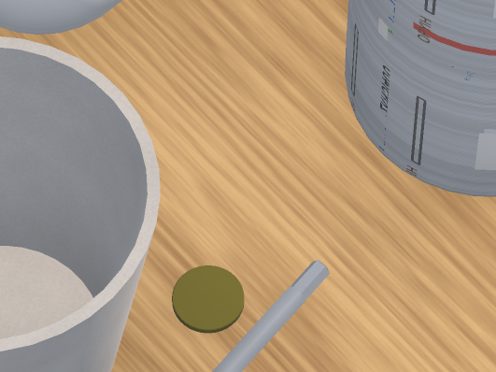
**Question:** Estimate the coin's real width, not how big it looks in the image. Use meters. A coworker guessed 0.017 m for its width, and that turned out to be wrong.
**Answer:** Measured across, the coin comes to 0.018 m.

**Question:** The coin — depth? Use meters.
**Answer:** Measured from the camera, the coin is 0.94 m away.

